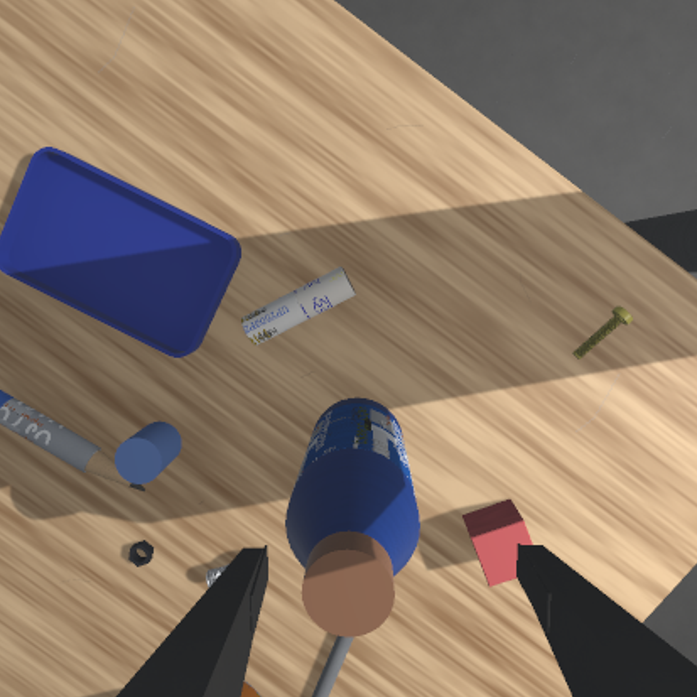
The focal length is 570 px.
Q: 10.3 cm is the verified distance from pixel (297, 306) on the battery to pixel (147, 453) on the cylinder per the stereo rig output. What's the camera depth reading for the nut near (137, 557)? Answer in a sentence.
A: Along the camera's viewing axis, the nut near (137, 557) is 31.7 cm out.
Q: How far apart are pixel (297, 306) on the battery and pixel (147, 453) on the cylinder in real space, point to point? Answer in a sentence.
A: Going straight from pixel (297, 306) on the battery to pixel (147, 453) on the cylinder covers 10.3 cm.
